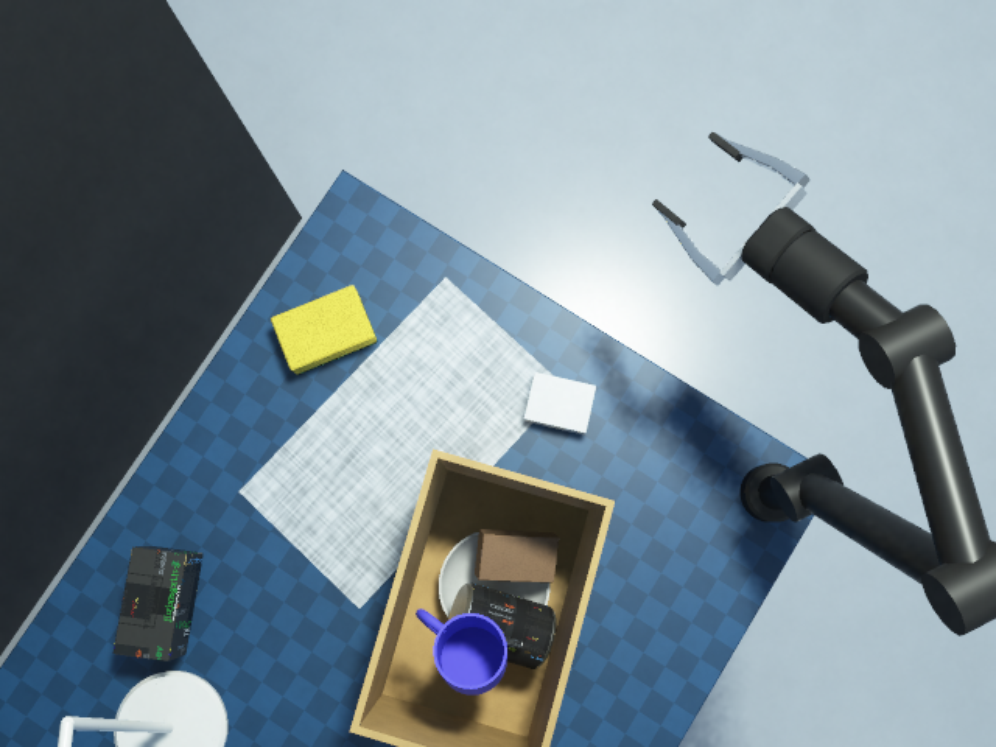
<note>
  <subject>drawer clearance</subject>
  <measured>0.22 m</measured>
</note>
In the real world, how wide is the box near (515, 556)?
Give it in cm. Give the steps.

Depth ≈ 123.6 cm
Endpoints: (515, 581), (517, 531)
Apparent span = √((517 − 515)² + (581 − 531)²) = 50 px
Focal length ≈ 1050 px
Real span = depth × apparent span / focal length = 123.6 × 50 / 1050 = 5.9 cm
